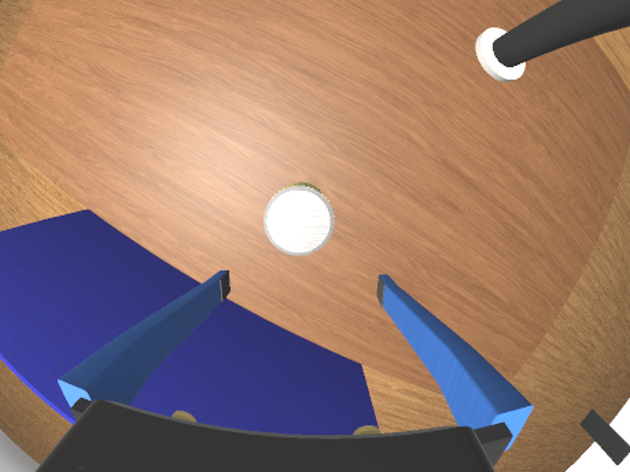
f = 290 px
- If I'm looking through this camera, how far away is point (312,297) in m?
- approx. 0.415 m
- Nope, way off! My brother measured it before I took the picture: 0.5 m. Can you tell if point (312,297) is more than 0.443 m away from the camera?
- yep
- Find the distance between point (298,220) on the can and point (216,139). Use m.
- approx. 0.23 m
